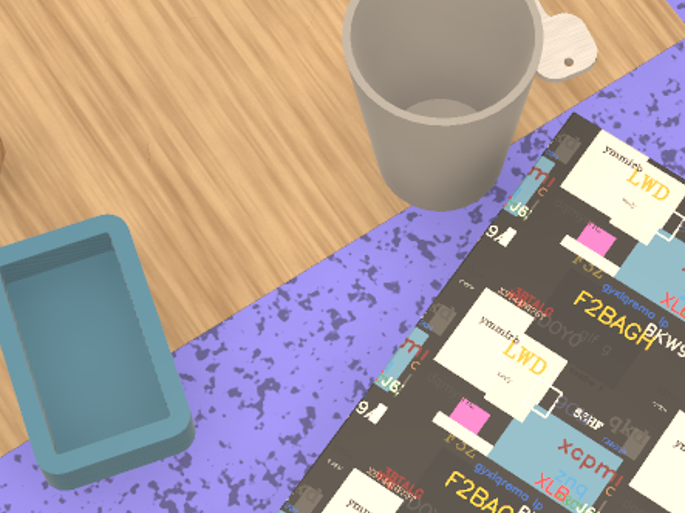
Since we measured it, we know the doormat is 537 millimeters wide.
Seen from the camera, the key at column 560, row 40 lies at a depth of 938 millimeters.
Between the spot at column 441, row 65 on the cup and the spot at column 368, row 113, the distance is 73 millimeters.
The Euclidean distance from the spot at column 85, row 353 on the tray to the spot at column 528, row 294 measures 176 millimeters.
